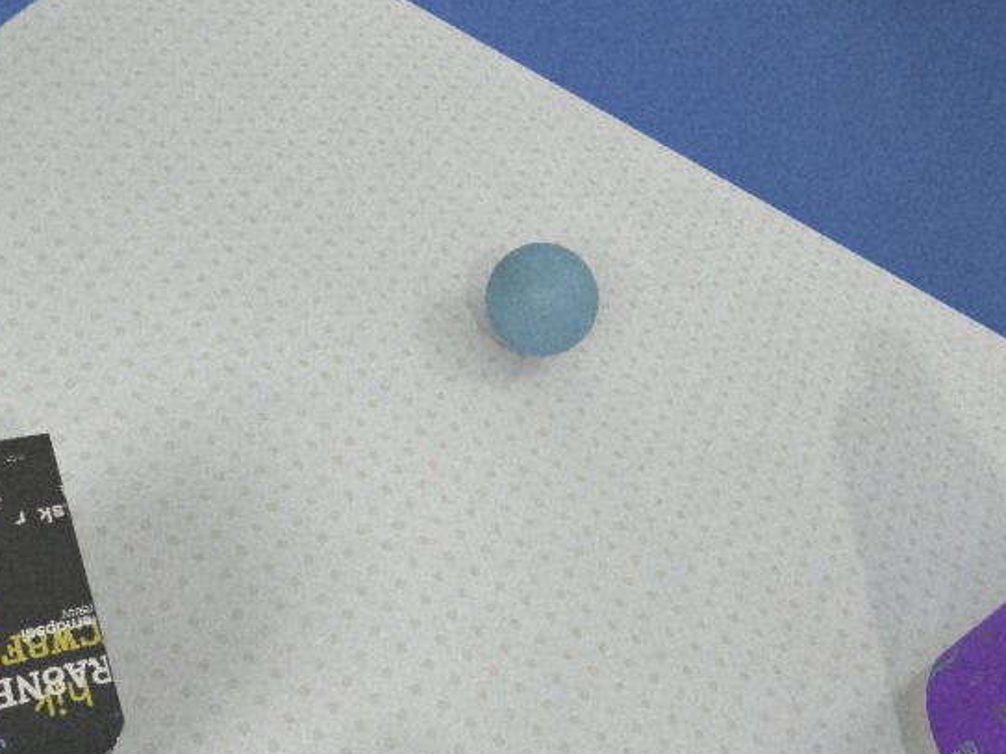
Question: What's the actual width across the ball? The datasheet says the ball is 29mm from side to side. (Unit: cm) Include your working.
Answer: Real size = 2.9 cm (your figure)
So the width is 2.9 cm.
